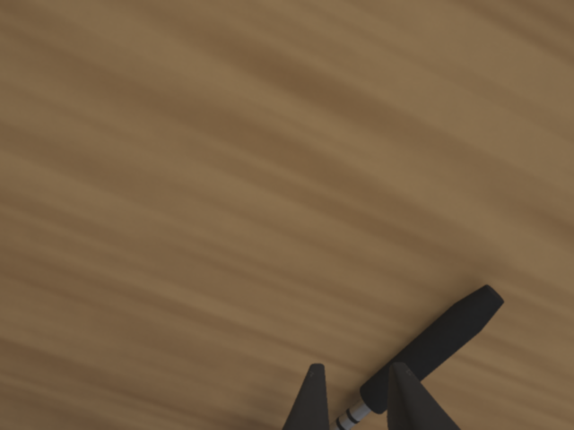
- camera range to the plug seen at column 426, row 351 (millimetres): 88
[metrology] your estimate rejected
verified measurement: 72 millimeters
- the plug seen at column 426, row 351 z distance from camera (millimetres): 72
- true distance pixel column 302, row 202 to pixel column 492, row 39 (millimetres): 33
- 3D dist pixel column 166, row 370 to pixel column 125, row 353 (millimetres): 8
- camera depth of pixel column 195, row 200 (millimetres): 68
